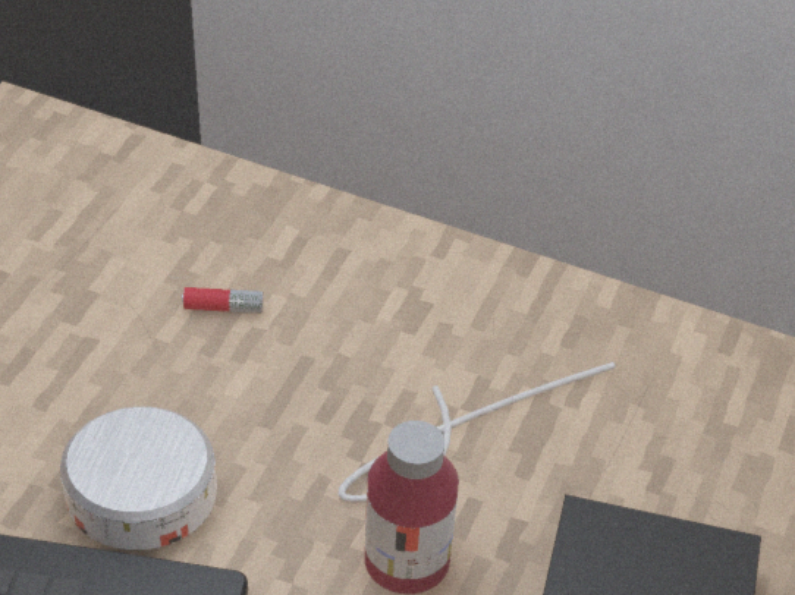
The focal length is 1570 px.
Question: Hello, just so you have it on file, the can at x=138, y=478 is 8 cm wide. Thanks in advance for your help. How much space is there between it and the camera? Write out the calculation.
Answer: Real size = 8.0 cm (from the question)
Endpoints: (64, 489), (215, 467)
Size in pixels = sqrt((215 - 64)**2 + (489 - 467)**2) = 153 px
Distance from the camera = focal length * real size / size in pixels = 1570 * 8.0 / 153 = 82.1 cm
